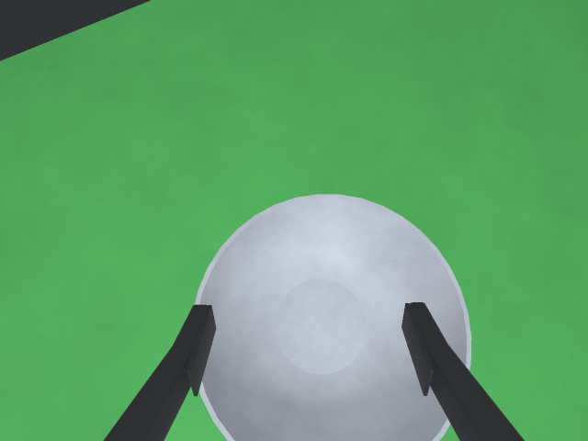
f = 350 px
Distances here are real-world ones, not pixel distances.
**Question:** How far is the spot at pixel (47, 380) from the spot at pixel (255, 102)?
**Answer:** 277 mm

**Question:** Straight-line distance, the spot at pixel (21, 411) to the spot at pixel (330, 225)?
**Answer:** 257 mm

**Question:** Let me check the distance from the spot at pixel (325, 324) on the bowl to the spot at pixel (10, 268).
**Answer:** 249 mm

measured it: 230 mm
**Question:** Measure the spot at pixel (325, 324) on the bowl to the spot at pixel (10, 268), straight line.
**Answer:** 230 mm

